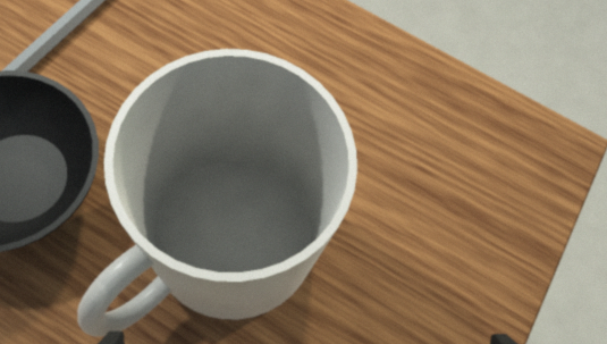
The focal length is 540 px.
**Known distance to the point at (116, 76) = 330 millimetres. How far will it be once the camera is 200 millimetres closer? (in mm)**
That would be 130 millimetres.

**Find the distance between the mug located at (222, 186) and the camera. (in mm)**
Depth: 307 millimetres.

